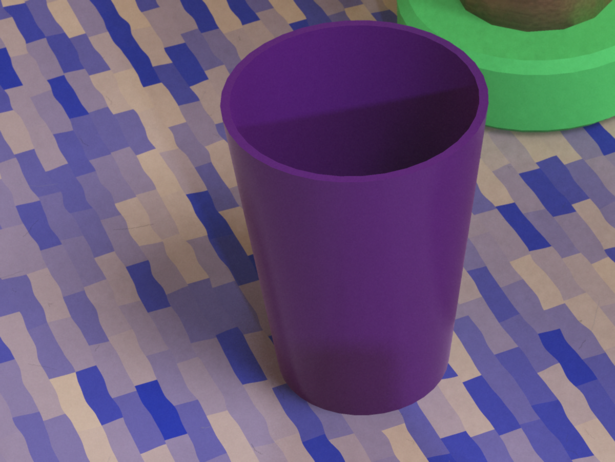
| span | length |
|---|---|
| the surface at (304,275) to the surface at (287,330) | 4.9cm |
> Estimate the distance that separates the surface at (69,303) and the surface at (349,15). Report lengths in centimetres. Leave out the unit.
28.4
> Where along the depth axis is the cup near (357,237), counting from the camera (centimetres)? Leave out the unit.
101.4
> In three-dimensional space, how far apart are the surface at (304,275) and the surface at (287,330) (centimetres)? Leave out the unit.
4.9
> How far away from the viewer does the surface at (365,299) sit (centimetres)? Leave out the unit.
104.3
